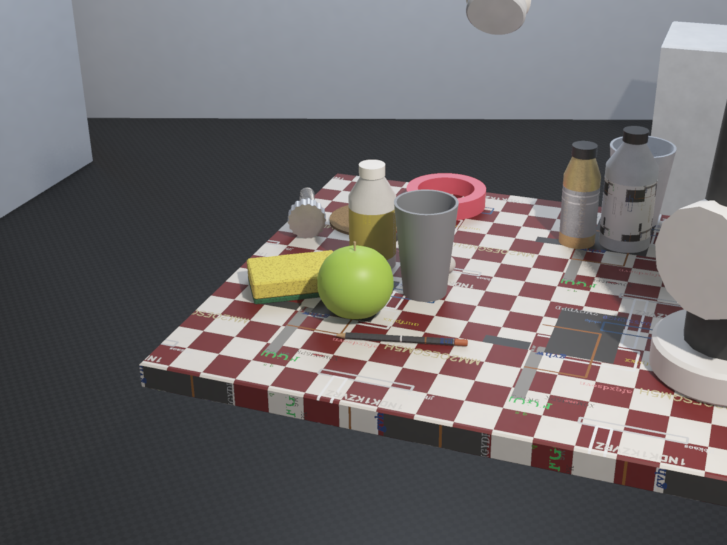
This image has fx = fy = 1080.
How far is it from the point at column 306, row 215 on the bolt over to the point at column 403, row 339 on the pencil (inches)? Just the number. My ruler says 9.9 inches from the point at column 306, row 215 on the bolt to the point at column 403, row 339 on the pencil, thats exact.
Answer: 9.9
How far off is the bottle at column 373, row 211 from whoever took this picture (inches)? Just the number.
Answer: 43.1
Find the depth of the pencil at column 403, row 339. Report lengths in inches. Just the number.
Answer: 39.3
